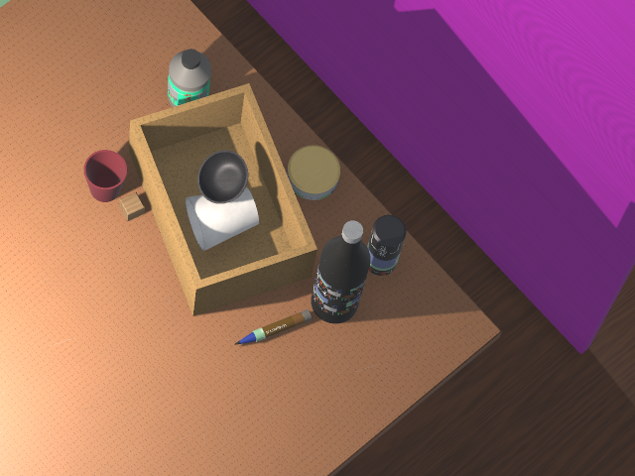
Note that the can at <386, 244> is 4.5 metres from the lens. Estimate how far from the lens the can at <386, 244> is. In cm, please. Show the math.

Depth ~ 450.0 cm, as given
No estimate is needed, so the answer is 450.0 cm.
